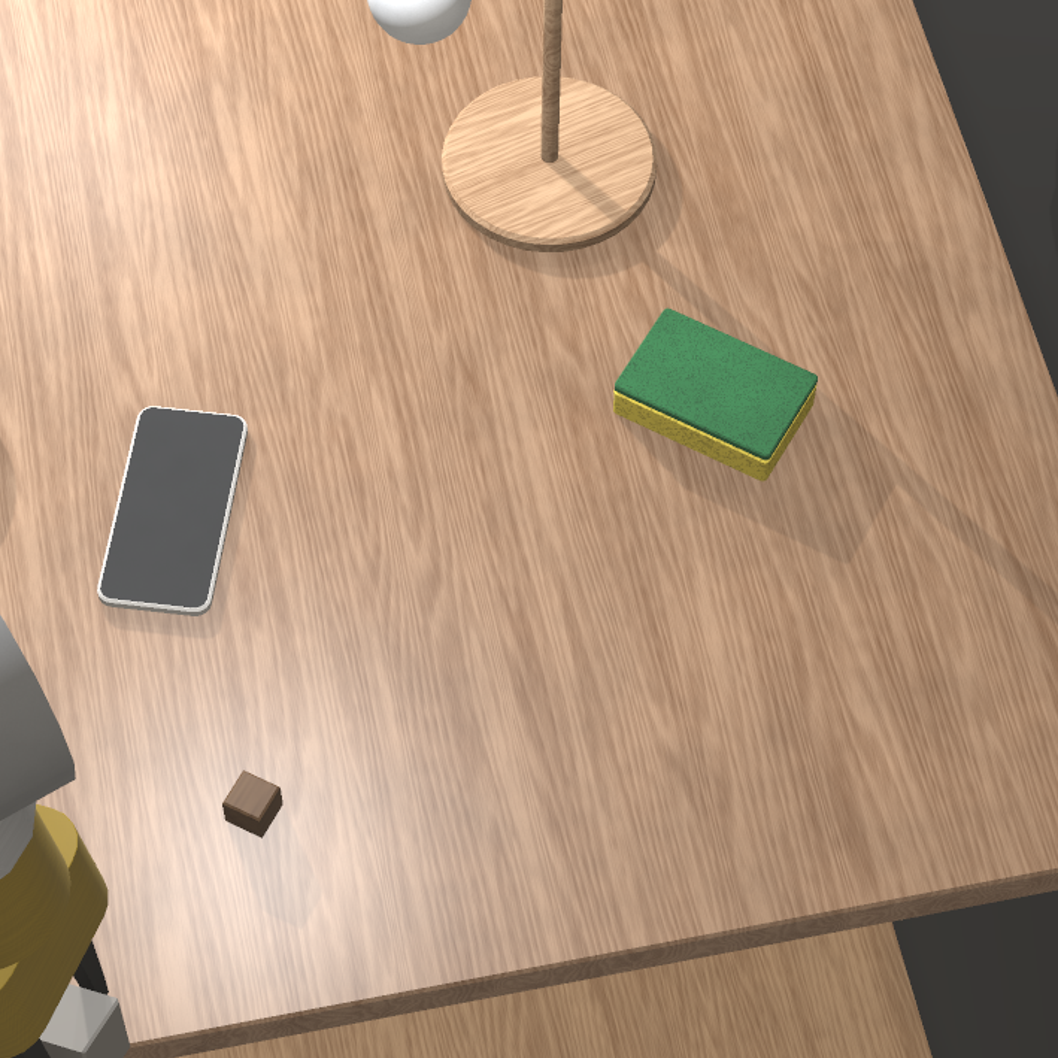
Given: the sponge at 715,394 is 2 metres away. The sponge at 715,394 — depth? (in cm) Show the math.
Distance = 200.0 cm (given)
No estimate is needed, so the answer is 200.0 cm.
